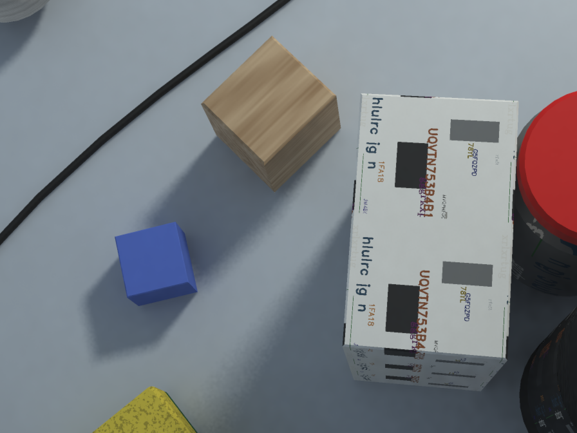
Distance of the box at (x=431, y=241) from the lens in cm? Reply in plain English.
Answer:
Maybe 49.9 centimeters.
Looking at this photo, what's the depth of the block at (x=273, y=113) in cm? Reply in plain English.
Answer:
Somewhere near 62.1 centimeters.
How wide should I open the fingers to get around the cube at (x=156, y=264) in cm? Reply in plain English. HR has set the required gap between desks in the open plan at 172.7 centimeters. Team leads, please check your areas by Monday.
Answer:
Around 3.4 centimeters, I'd say.
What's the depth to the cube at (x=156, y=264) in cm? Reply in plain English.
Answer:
The depth is 64.2 centimeters.
